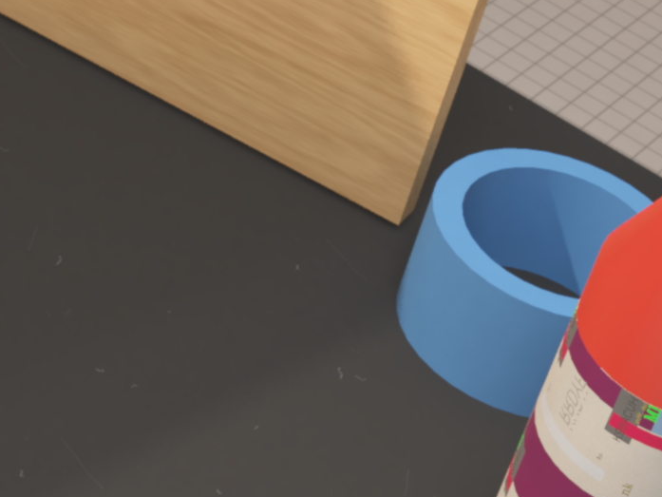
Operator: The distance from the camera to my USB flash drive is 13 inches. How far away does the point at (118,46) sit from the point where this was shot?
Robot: 40 inches.
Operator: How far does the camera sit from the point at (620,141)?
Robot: 110 inches.
